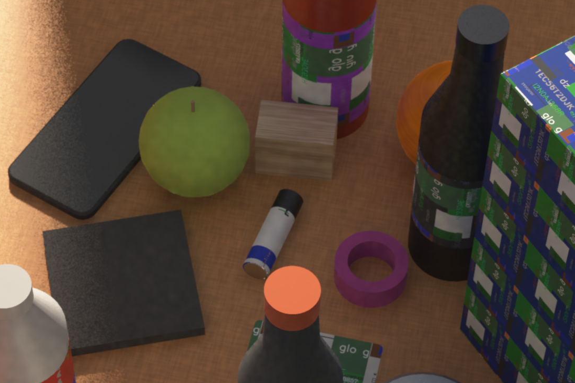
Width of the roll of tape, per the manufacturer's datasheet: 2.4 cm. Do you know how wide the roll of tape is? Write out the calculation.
Actual size = 2.4 cm (your figure)
There's nothing to calculate: the width is 2.4 cm.
